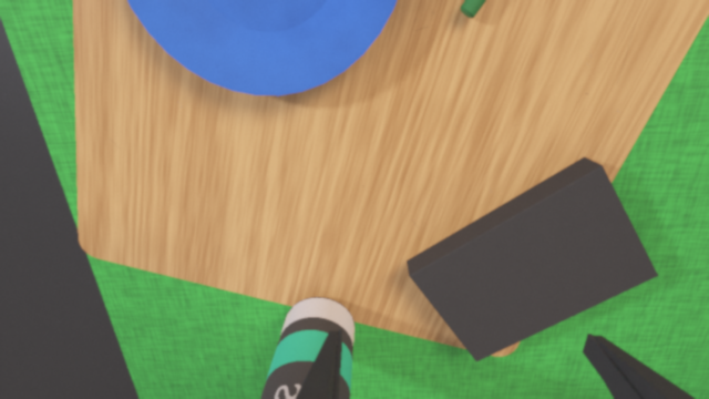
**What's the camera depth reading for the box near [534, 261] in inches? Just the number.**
9.1

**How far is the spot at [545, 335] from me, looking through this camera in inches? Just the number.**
11

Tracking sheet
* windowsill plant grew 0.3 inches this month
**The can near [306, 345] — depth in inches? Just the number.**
8.9

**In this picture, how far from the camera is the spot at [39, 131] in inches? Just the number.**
41.6

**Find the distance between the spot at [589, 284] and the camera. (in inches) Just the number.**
9.3

